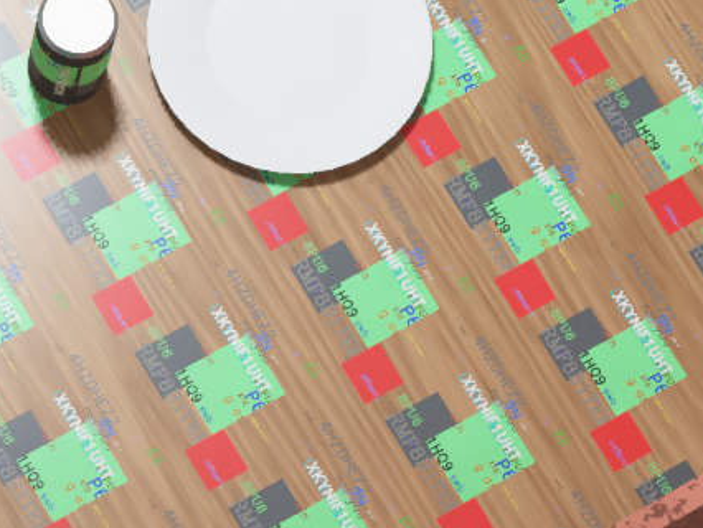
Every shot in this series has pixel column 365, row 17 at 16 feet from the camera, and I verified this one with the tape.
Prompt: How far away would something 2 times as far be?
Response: 32 feet

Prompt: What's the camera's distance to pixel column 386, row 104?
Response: 15.9 feet

